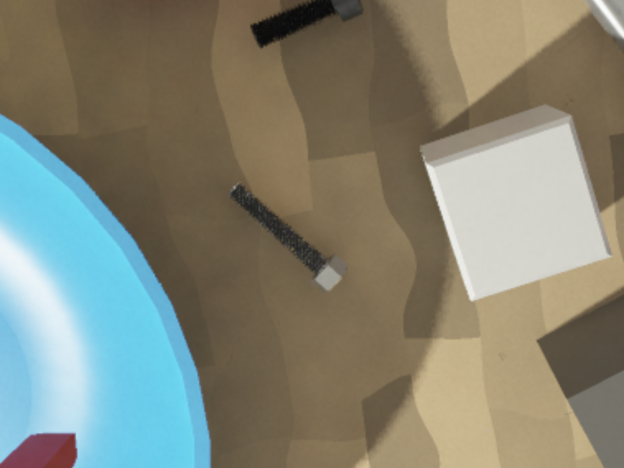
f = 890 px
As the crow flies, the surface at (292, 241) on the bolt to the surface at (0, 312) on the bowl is 7.1 cm.
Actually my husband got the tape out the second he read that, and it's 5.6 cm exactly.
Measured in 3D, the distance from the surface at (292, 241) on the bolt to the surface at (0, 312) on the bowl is 5.6 cm.
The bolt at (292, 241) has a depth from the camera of 16.2 cm.
